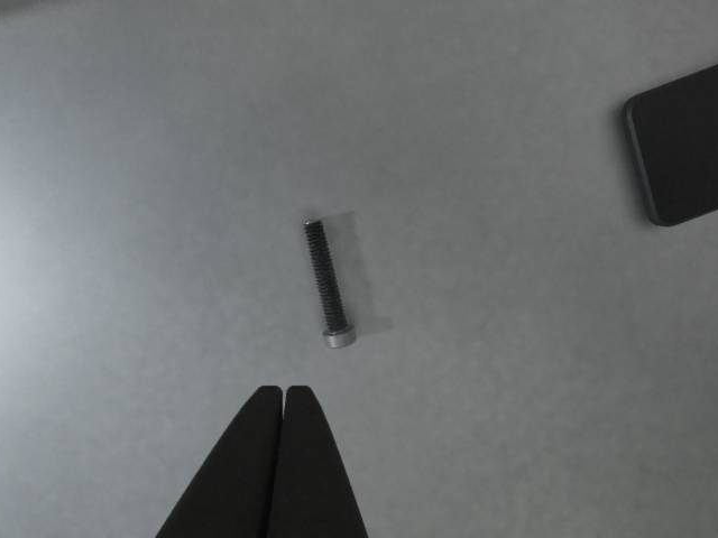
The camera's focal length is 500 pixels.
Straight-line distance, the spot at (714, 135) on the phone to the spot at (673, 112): 3 cm.
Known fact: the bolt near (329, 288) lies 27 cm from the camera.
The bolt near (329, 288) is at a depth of 27 cm.
